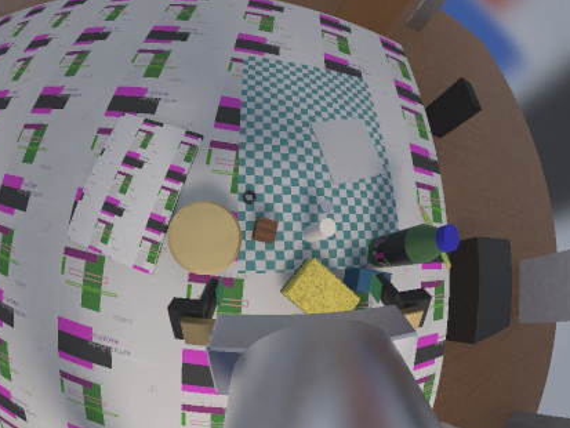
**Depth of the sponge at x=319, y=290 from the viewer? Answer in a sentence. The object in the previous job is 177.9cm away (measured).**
It's about 28.8cm away.

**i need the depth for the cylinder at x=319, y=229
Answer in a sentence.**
I'd say 27.7cm.

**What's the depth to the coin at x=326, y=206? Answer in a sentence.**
It's about 34.7cm away.

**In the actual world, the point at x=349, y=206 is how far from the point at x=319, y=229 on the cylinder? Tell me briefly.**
Approximately 10.5cm.

